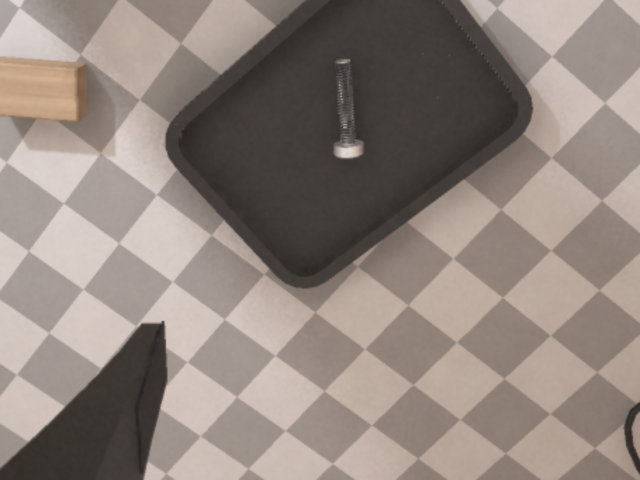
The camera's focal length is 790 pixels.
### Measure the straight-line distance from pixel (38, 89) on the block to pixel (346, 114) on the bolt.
The straight-line distance between pixel (38, 89) on the block and pixel (346, 114) on the bolt is 0.154 m.

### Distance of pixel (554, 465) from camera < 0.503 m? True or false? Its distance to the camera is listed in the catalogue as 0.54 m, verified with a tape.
False.

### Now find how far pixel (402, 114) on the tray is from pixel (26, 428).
A string stretched from pixel (402, 114) on the tray to pixel (26, 428) would measure 0.33 m.

